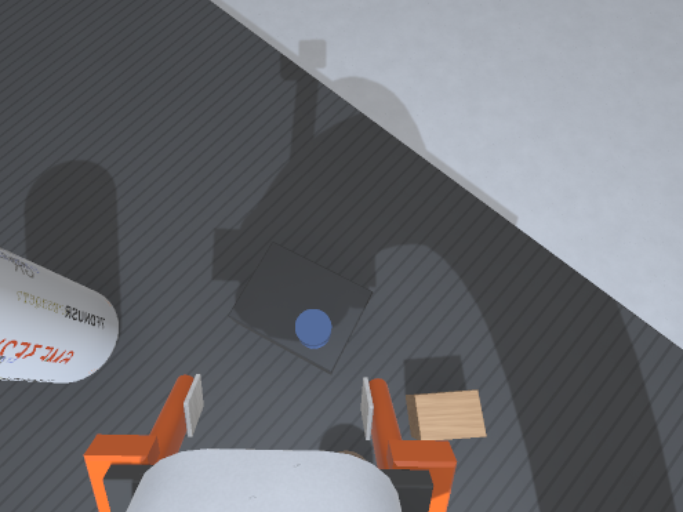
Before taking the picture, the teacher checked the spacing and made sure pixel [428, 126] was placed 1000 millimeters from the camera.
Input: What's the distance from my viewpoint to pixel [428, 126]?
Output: Relative to the camera, pixel [428, 126] sits at a depth of 1000 millimeters.
